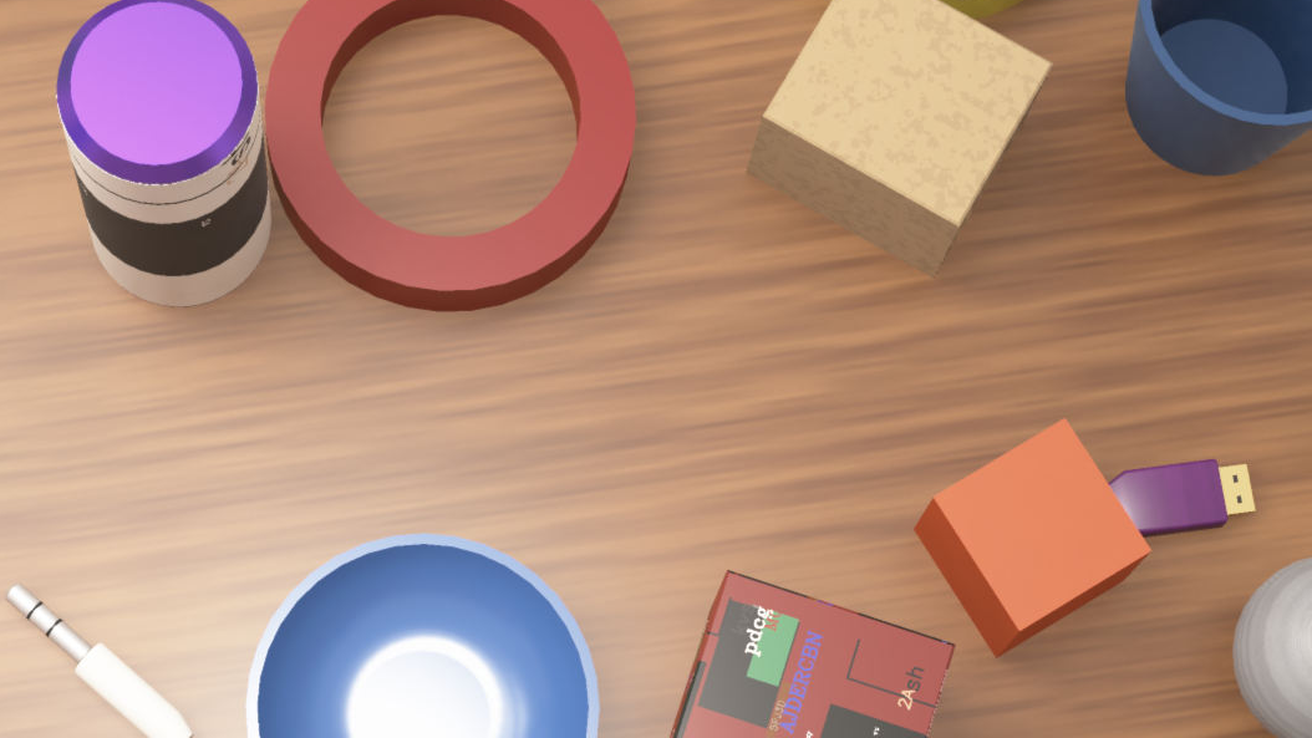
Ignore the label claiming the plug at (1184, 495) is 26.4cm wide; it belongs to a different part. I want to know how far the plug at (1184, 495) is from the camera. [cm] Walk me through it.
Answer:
True size ≈ 2.0 cm
Edges: (1177, 463), (1186, 532)
Size in the image = √((1186 − 1177)² + (532 − 463)²) = 70 px
Focal length ≈ 4010 px
Depth = focal length × true size ÷ size in the image = 4010 × 2.0 ÷ 70 = 114.6 cm
